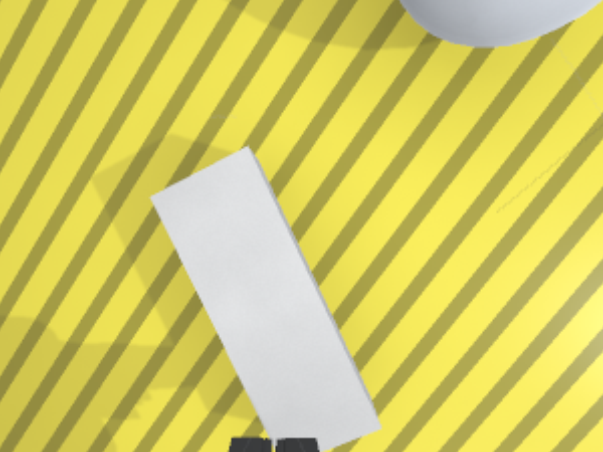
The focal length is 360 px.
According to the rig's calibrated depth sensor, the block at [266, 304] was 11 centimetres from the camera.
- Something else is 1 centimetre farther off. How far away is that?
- 12 centimetres
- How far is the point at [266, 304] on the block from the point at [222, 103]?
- Around 7.5 centimetres
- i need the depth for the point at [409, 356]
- Around 13.2 centimetres
